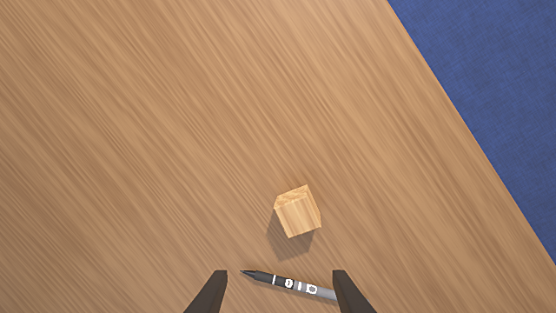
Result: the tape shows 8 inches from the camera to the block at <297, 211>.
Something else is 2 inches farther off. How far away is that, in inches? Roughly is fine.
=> 10
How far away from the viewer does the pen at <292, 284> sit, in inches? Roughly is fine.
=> 10
